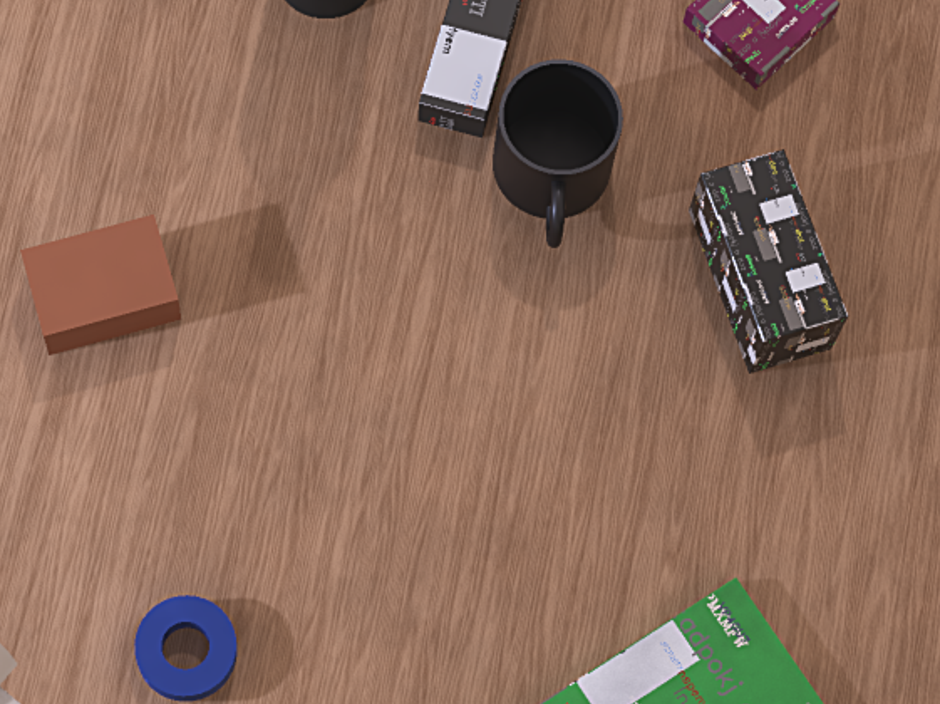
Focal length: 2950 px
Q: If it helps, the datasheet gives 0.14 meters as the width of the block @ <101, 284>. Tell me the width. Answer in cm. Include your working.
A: Real size = 14.0 cm (from the question)
No estimate is needed, so the answer is 14.0 cm.
